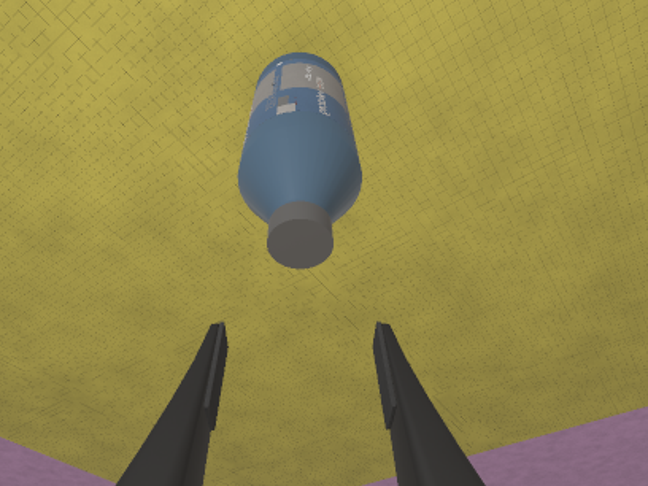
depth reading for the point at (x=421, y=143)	13.7 inches
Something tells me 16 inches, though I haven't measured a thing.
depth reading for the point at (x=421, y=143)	13.7 inches
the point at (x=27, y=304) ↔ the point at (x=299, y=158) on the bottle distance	16.4 inches
